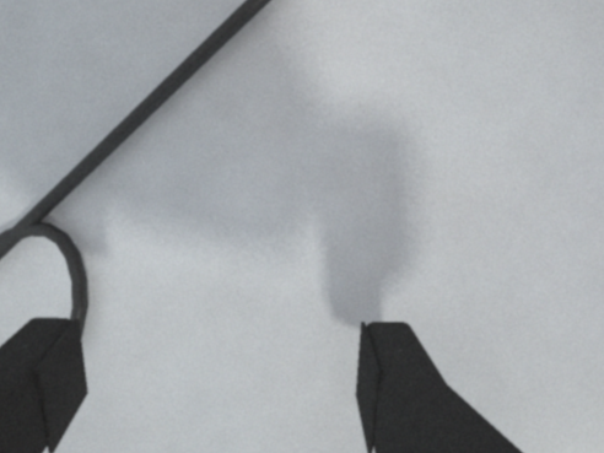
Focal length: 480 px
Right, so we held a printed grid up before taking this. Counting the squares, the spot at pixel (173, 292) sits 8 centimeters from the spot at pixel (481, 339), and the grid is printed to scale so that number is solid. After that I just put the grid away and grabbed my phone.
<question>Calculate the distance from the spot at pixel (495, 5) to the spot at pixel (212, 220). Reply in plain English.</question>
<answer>It comes to 8.7 centimeters.</answer>
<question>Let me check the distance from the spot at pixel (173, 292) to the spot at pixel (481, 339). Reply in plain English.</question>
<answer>Straight line: 8 centimeters.</answer>
